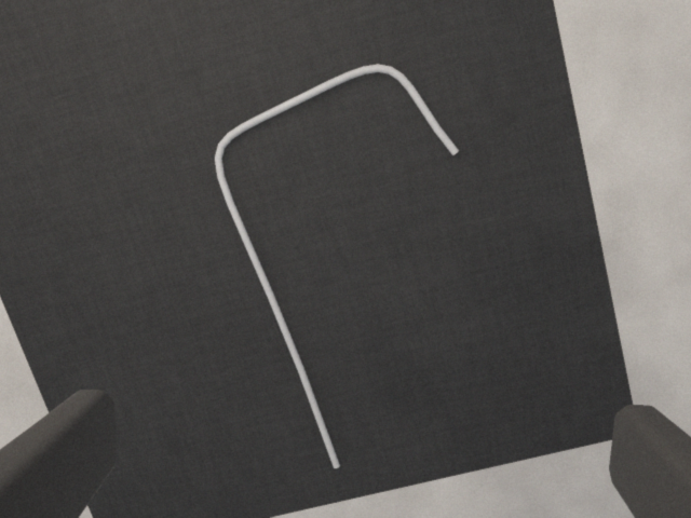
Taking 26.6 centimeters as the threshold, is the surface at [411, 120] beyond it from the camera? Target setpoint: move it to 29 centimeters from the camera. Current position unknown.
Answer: Yes.
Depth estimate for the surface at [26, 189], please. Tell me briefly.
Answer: Around 38.3 centimeters.
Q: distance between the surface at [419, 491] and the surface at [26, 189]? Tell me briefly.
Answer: I get 32.7 centimeters.
